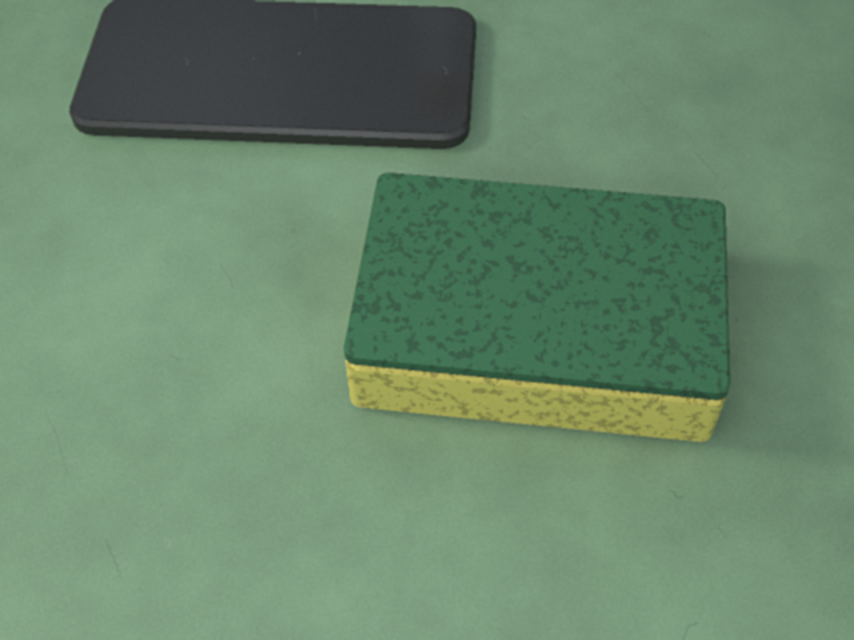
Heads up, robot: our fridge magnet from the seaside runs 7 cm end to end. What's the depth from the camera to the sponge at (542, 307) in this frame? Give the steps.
True size ≈ 11.4 cm
Opposite edges: (355, 291), (728, 322)
Size in pixels = √((728 - 355)² + (322 - 291)²) = 374 px
Focal length ≈ 1160 px
Distance = focal length · true size / size in pixels = 1160 · 11.4 / 374 = 35.4 cm
